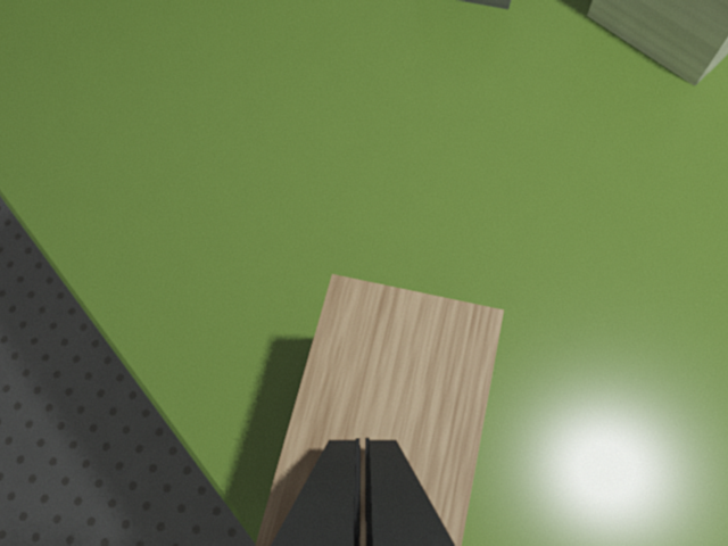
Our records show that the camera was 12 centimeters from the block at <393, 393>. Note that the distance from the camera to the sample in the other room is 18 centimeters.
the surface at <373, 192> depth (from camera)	20 centimeters
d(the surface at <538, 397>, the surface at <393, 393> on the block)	7 centimeters
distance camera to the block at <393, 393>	12 centimeters
